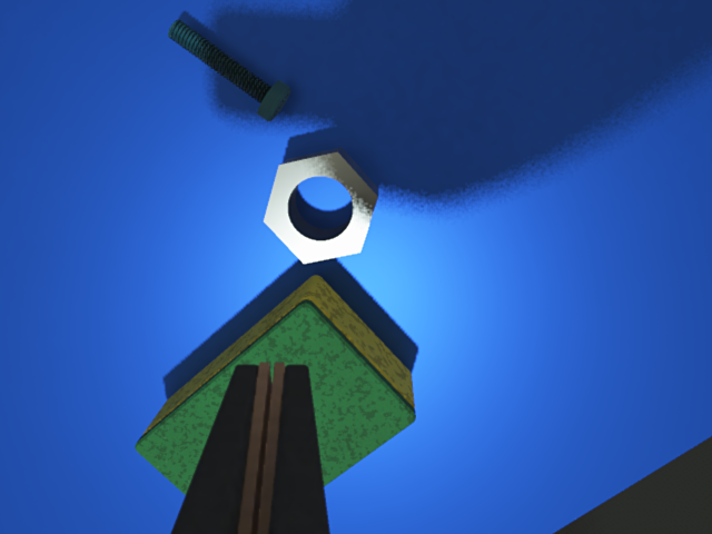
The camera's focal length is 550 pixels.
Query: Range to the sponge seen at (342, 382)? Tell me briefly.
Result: That's 209mm.
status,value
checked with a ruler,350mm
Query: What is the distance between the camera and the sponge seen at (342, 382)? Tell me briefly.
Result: That's 350mm.
